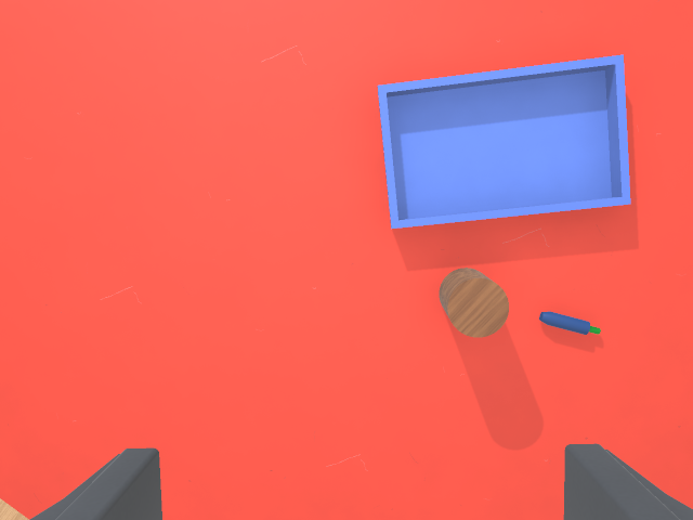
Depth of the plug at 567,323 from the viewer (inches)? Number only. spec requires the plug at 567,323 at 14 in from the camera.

17.1

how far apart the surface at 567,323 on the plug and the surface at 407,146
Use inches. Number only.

7.9

